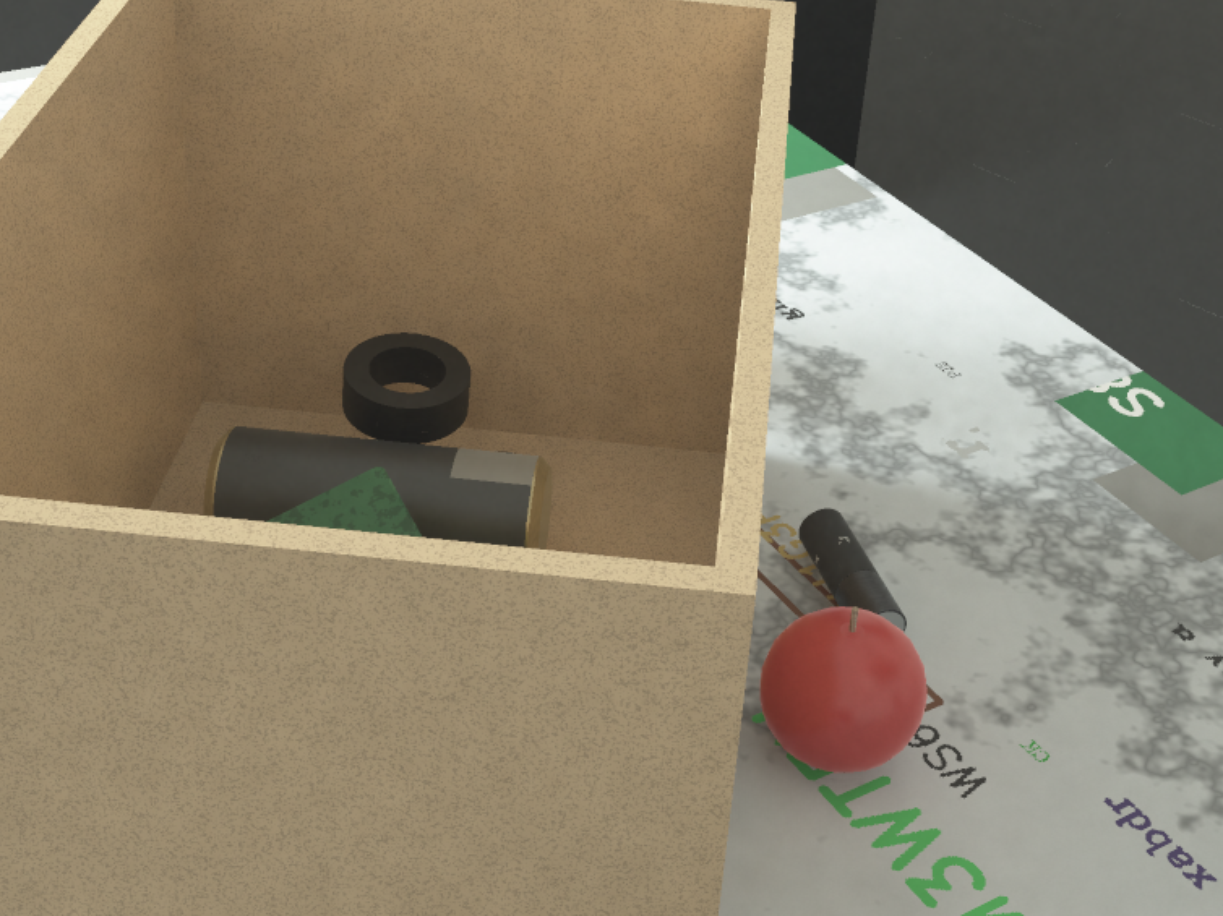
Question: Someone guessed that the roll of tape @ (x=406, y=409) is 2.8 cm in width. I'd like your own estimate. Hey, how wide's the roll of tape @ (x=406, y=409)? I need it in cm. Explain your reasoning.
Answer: Distance from the camera ≈ 82.4 cm
Edge pixels: (342, 382), (468, 392)
Apparent size = √((468 - 342)² + (392 - 382)²) = 126 px
Focal length ≈ 2000 px
Real size = distance from the camera × apparent size / focal length = 82.4 × 126 / 2000 = 5.2 cm
